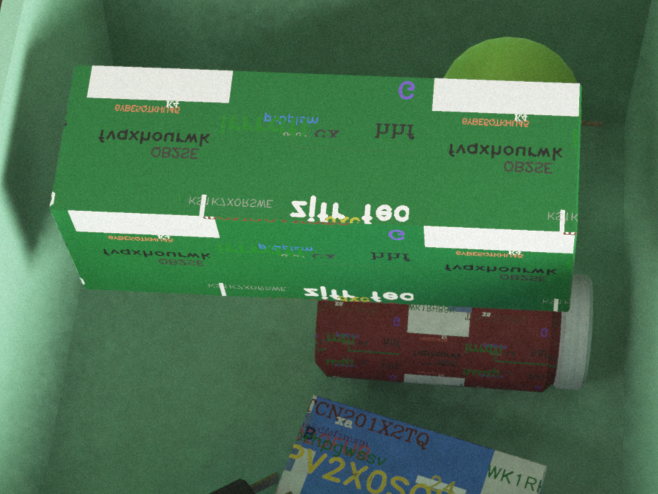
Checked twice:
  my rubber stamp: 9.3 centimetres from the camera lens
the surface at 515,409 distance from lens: 92.8 centimetres.
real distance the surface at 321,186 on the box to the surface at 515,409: 23.3 centimetres.
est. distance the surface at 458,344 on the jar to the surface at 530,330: 3.5 centimetres.
